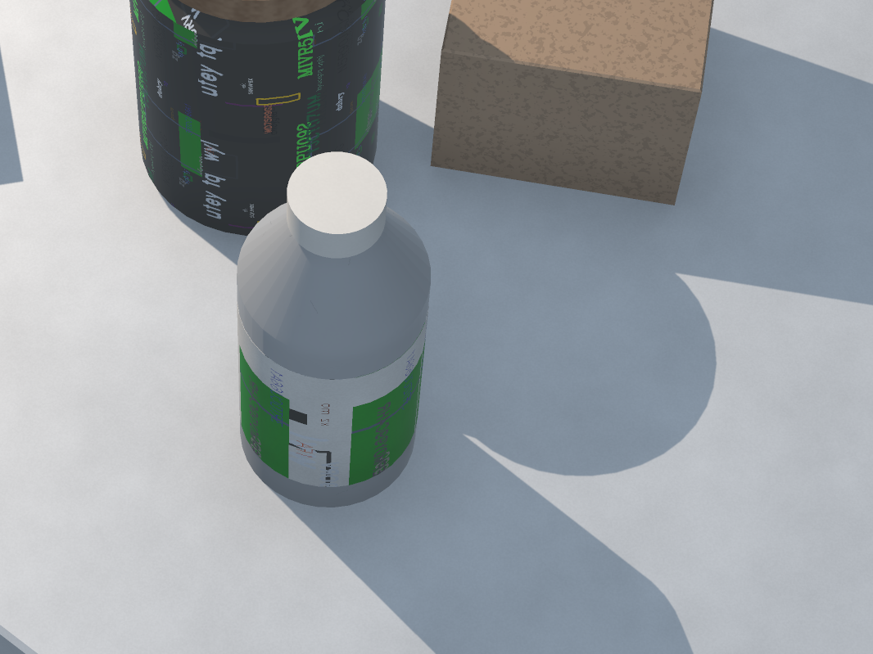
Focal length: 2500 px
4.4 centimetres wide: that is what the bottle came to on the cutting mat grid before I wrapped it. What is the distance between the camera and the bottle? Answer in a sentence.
The camera is 56.5 centimetres from the bottle.

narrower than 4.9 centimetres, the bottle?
Yes.

